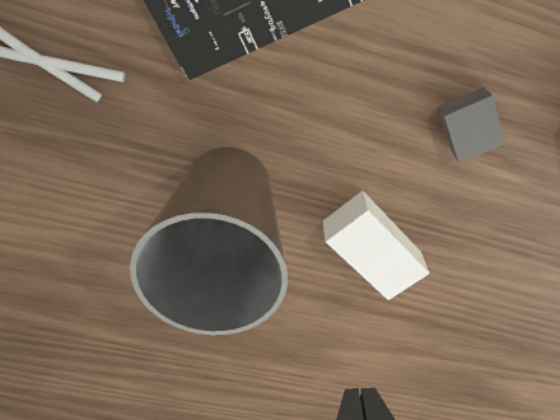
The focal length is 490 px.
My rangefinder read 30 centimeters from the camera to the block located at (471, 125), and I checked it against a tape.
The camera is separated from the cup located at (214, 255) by 32.1 centimeters.
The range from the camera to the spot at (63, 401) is 46.6 centimeters.
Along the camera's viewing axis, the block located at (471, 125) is 30 centimeters out.
